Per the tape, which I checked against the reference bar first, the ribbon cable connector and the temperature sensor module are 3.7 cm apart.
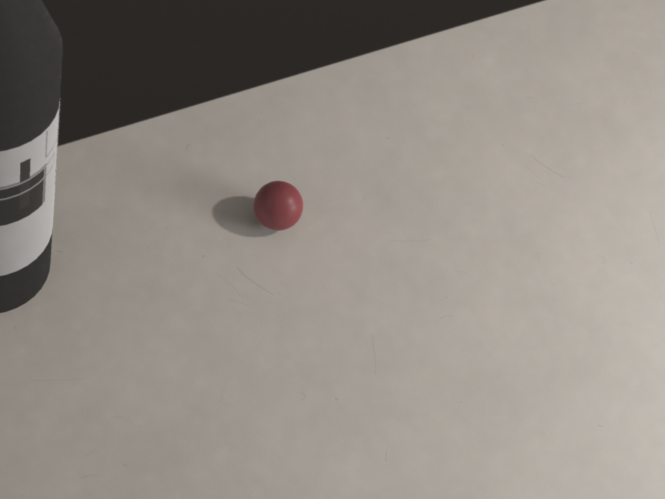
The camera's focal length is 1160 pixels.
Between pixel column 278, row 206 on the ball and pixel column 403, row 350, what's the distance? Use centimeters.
About 12.1 cm
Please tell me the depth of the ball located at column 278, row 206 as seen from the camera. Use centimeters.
About 73.5 cm
